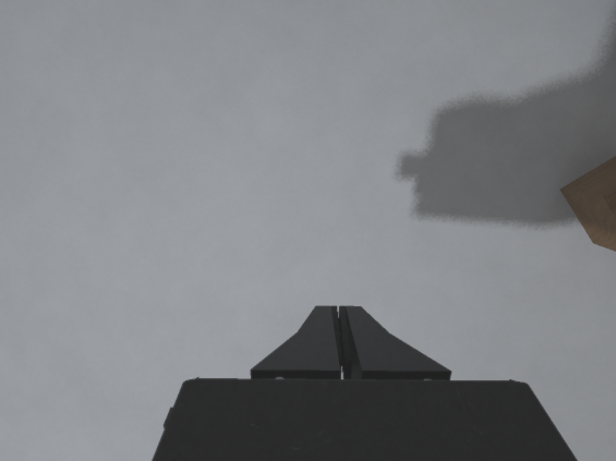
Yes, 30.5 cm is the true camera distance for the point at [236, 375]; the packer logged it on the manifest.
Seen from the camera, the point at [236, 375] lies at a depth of 30.5 cm.
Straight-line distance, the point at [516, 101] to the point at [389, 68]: 8.8 cm.
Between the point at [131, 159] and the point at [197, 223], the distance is 7.1 cm.
